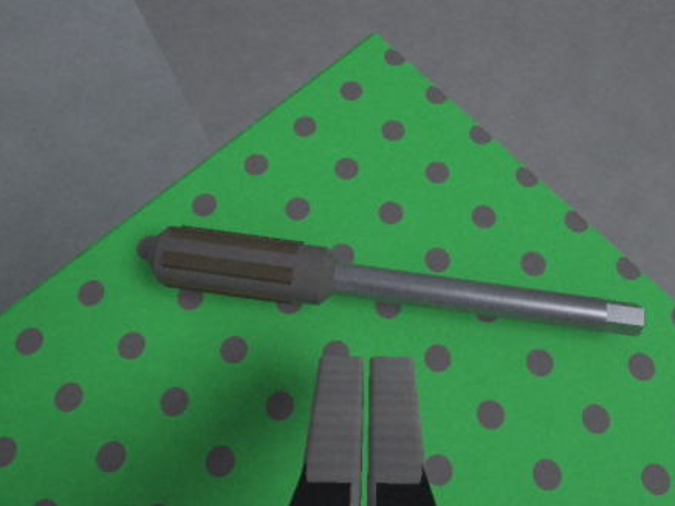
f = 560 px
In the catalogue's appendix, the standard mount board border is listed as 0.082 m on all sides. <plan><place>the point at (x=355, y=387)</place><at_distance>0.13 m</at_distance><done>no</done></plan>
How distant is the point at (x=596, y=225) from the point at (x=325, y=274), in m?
about 1.001 m

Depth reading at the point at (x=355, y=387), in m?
about 0.105 m

